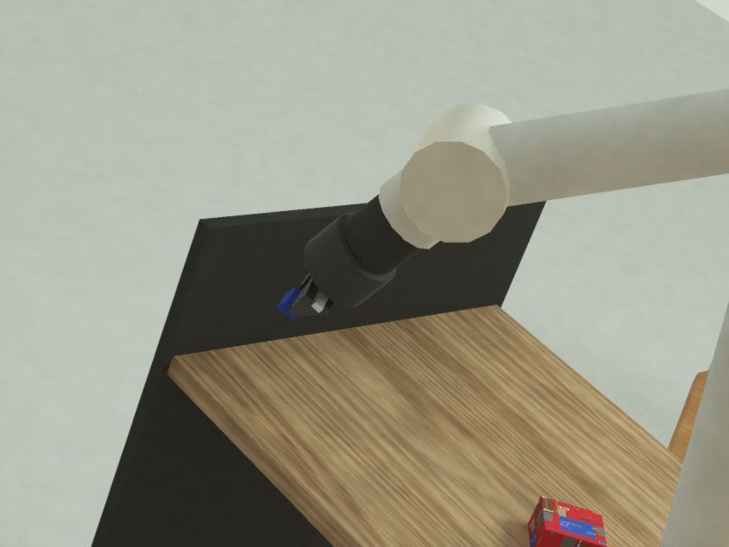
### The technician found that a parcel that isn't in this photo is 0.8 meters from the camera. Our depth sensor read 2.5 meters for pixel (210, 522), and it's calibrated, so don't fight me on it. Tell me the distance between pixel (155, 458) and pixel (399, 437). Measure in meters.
0.3 meters.

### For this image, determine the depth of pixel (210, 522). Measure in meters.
2.5 meters.

